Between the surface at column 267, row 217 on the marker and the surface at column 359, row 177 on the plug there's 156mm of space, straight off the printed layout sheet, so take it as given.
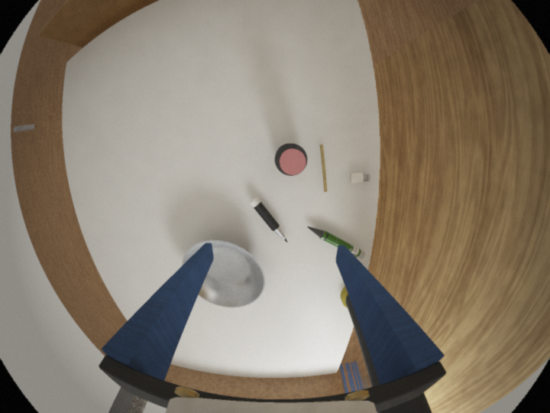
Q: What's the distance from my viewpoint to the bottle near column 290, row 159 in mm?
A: 190
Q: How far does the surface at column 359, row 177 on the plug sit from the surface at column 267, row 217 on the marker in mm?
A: 156
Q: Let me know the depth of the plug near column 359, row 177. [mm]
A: 281
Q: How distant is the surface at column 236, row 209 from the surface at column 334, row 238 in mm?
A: 170
